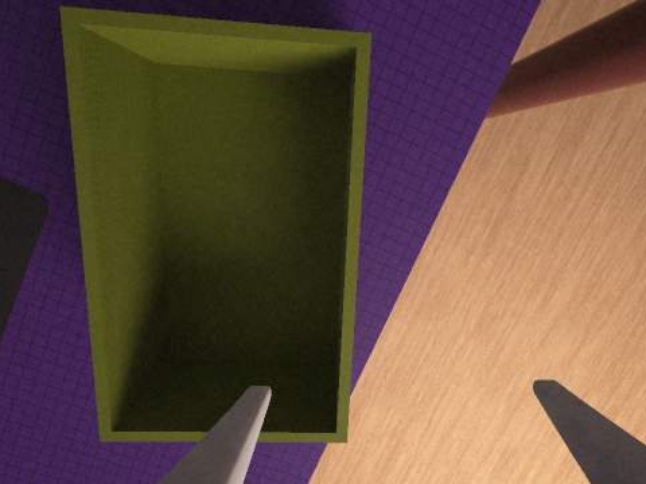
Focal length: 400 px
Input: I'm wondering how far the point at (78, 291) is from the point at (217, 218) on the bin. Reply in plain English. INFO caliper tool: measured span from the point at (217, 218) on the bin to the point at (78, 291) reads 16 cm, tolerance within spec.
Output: The Euclidean distance from the point at (217, 218) on the bin to the point at (78, 291) measures 16 cm.
